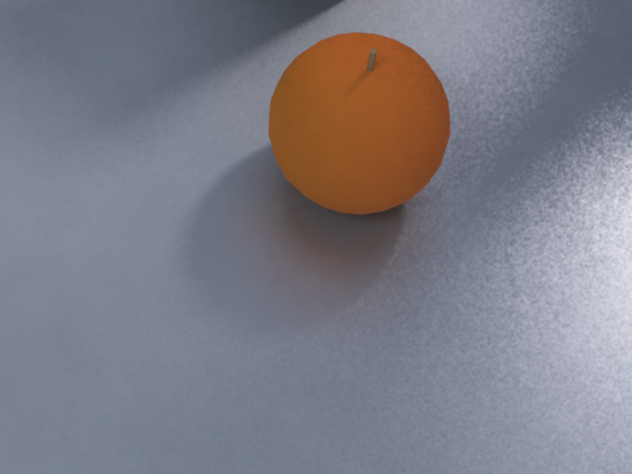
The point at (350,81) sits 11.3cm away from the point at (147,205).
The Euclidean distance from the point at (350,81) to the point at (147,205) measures 11.3cm.
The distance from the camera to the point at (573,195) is 60.5cm.
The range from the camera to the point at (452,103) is 62.8cm.
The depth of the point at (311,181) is 54.8cm.
